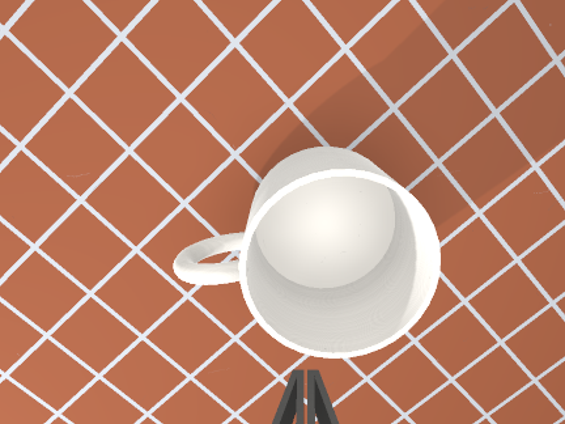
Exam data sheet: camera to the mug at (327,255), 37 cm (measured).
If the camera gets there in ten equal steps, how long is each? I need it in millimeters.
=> 37 millimeters
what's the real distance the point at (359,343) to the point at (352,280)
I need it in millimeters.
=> 91 millimeters
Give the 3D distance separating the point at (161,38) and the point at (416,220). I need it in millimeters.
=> 214 millimeters
